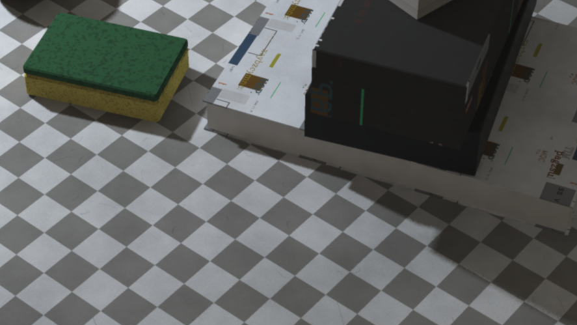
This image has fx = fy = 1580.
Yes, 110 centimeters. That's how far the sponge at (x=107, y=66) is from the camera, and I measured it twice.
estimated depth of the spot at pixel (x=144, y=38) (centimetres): 112.2
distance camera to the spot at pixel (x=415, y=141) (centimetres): 102
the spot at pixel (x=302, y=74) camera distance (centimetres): 109.6
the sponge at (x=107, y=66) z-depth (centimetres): 110
